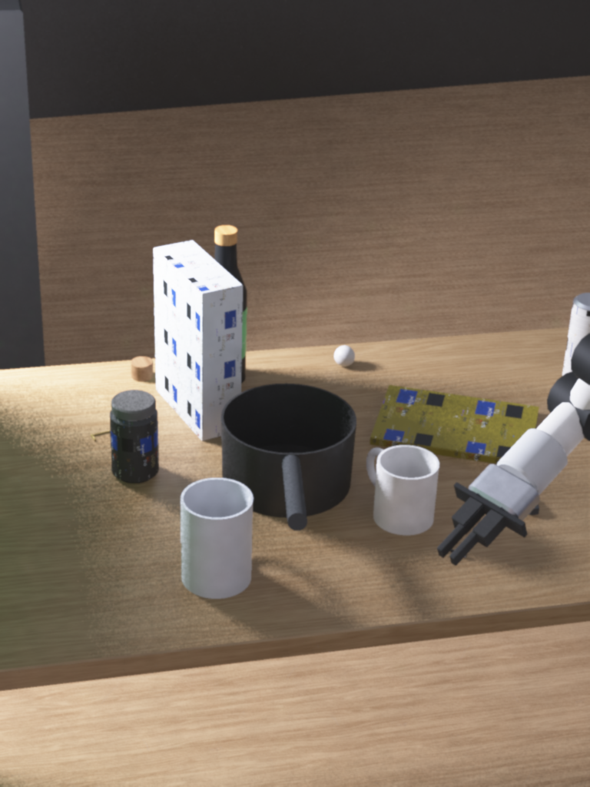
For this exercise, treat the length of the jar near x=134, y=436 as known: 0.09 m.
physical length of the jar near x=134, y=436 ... 0.09 m.
